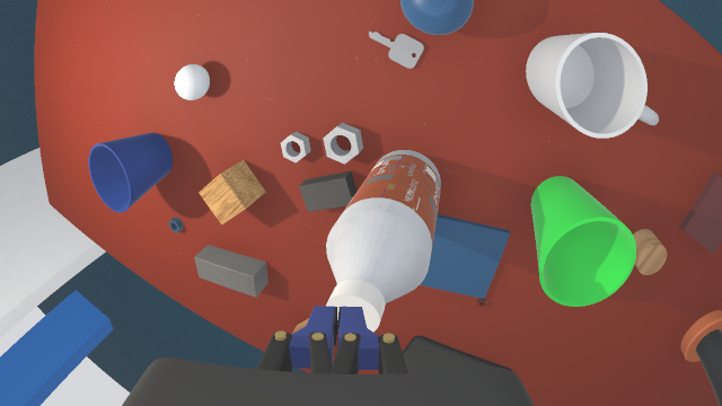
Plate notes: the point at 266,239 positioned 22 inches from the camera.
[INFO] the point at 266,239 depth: 22 inches.
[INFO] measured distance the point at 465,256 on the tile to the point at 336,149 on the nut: 9.1 inches.
